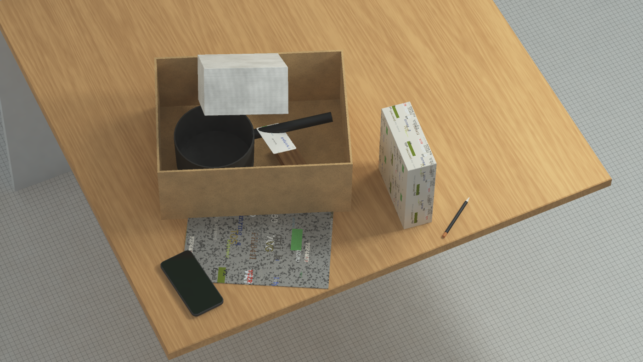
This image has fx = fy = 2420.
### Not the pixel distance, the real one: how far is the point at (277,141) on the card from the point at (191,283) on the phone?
0.35m

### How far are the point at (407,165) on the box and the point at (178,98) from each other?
0.6m

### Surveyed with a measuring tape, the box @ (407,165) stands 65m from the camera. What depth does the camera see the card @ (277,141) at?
5.08m

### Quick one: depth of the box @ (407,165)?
That 65m doesn't fit this picture. I'd estimate 4.91m.

